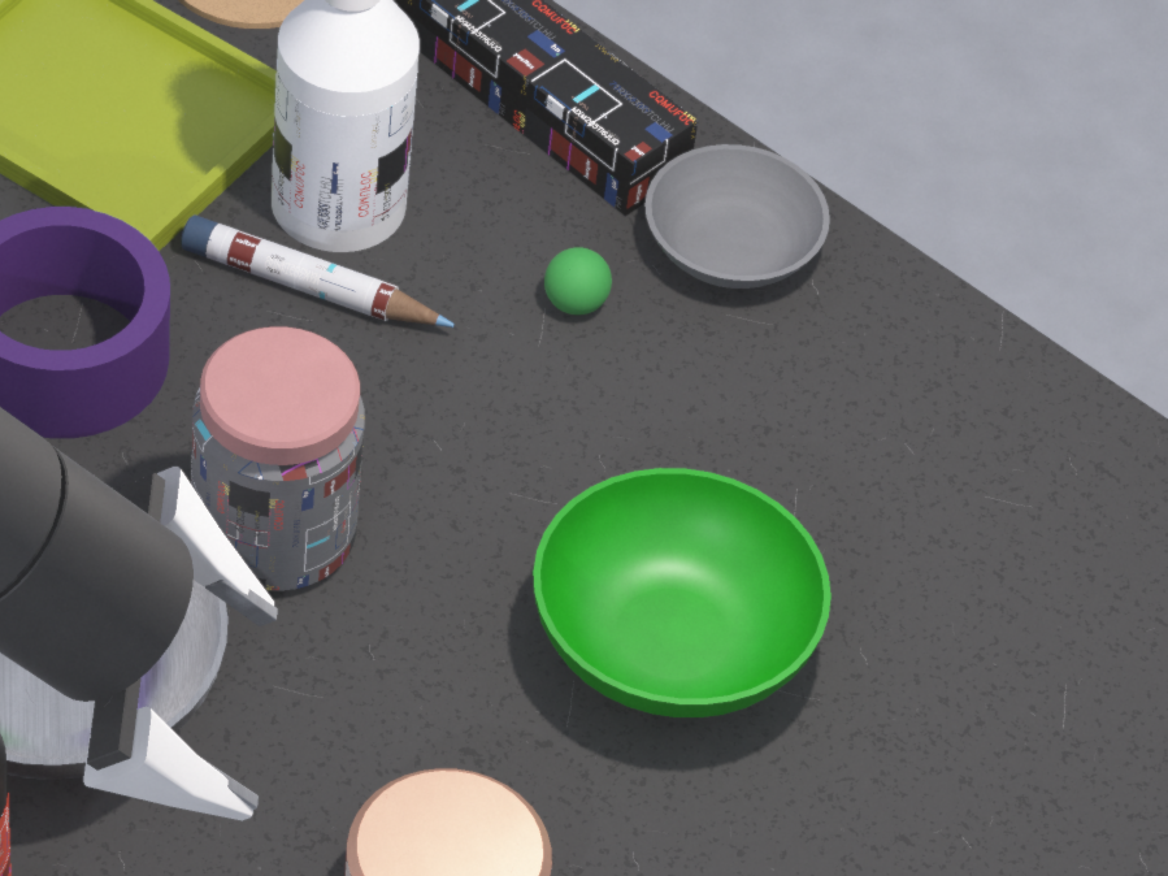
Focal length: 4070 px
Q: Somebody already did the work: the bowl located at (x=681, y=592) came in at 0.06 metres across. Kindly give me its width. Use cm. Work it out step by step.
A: True size ≈ 6.0 cm (as stated)
No estimate is needed, so the answer is 6.0 cm.
